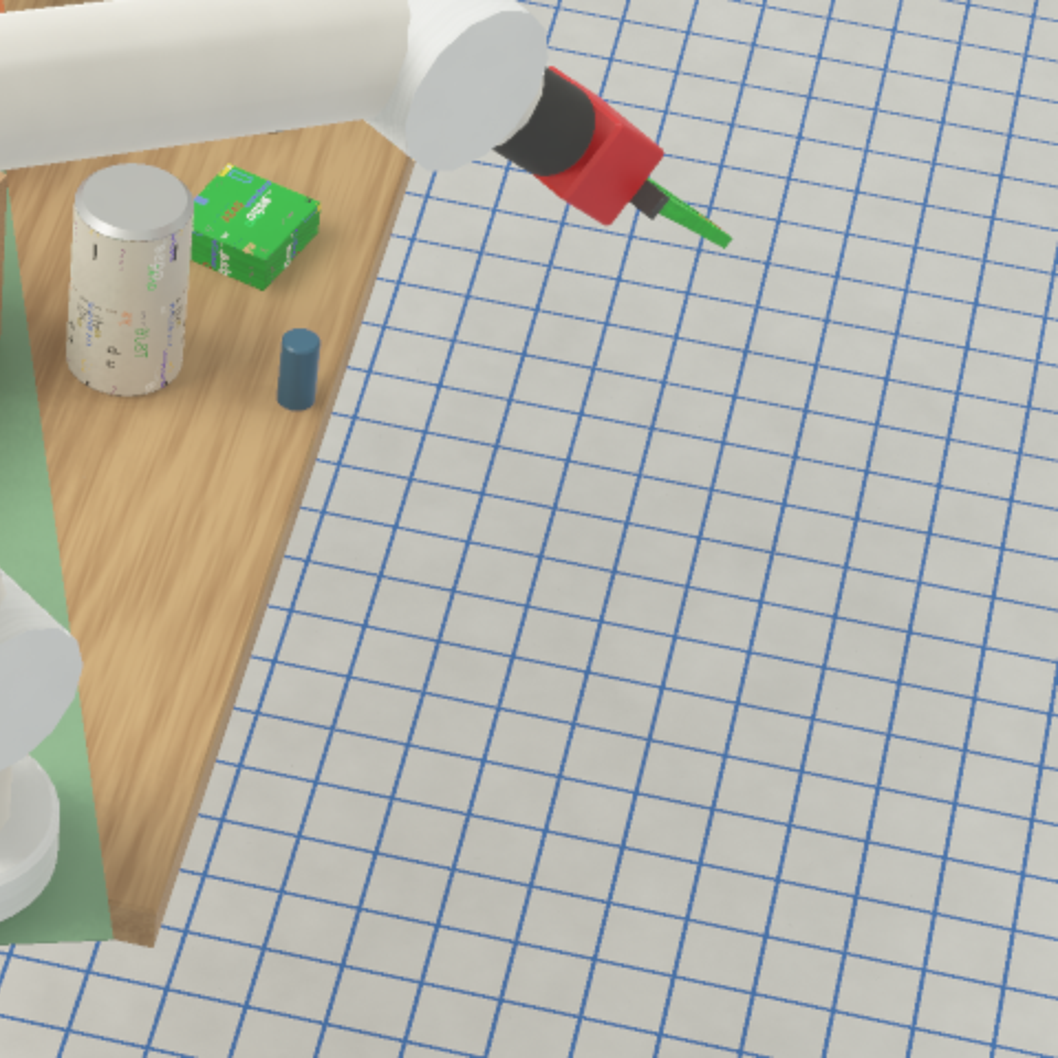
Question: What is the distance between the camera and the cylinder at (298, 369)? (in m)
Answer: 2.96 metres

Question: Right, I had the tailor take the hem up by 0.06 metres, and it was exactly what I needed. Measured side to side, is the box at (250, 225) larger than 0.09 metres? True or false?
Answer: False

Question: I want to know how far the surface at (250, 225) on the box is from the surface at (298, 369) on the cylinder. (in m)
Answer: 0.14 metres

